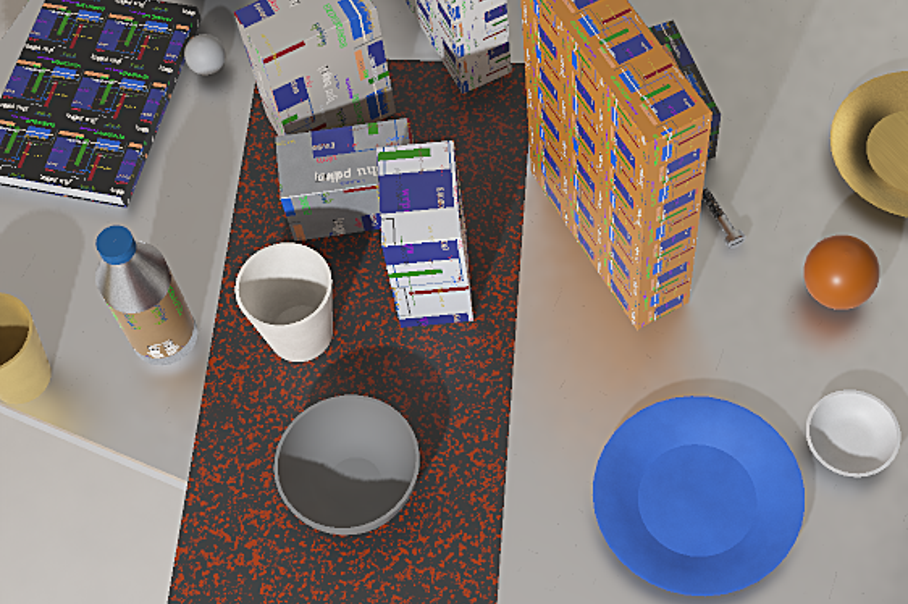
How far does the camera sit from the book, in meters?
1.54m.
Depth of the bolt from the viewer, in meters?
1.45m.
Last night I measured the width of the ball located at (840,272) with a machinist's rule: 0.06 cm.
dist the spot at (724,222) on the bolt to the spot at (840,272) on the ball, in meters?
0.13m.
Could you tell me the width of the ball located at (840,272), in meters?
It looks closer to 0.06m, so I'd double-check that 0.06 cm.
